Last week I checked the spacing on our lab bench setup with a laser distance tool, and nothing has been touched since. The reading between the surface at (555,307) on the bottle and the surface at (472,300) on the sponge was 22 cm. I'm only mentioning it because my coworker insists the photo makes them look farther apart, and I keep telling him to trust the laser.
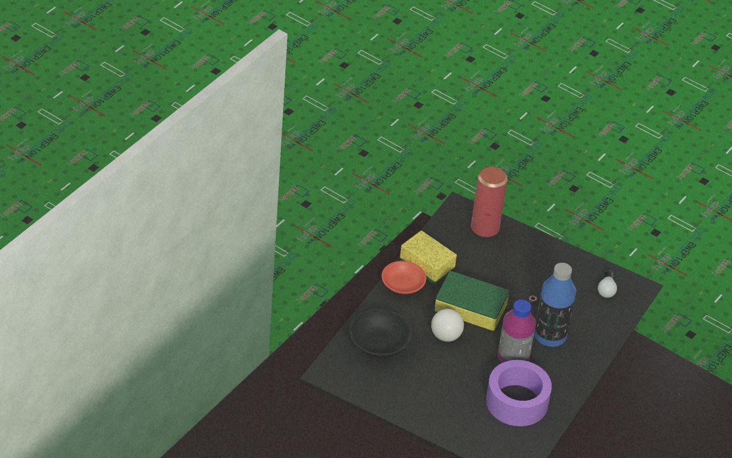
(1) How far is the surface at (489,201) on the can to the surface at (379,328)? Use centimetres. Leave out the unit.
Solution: 43
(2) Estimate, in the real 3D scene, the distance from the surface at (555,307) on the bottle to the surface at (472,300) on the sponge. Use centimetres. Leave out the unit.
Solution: 22
